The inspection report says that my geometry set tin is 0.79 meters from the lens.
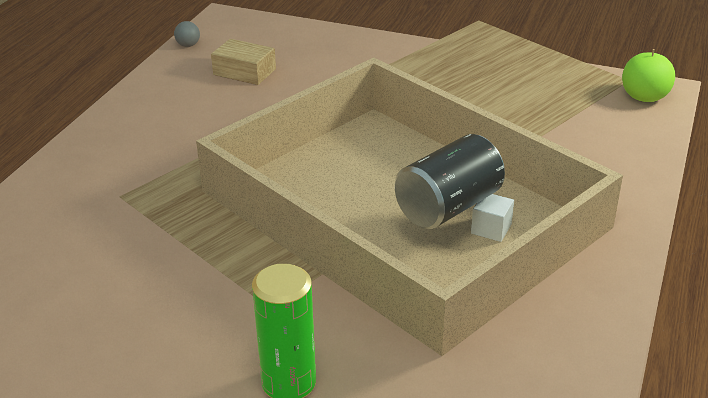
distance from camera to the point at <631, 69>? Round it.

1.35 meters

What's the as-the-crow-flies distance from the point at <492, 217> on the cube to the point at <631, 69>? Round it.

0.39 meters

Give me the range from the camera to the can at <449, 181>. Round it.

1.04 meters

